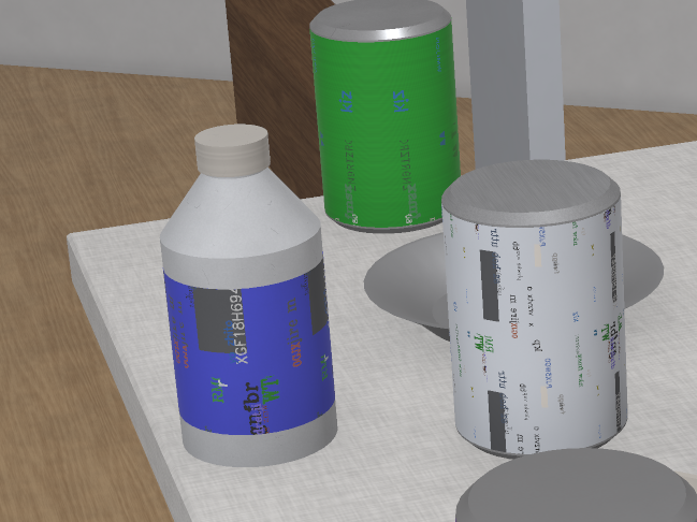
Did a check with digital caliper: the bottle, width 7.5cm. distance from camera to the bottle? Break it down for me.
Real size = 7.5 cm (as stated)
Edges: (166, 302), (326, 288)
Size in the image = √((326 − 166)² + (302 − 288)²) = 161 px
Focal length ≈ 2400 px
Distance from the camera = focal length × real size / size in the image = 2400 × 7.5 / 161 = 111.8 cm
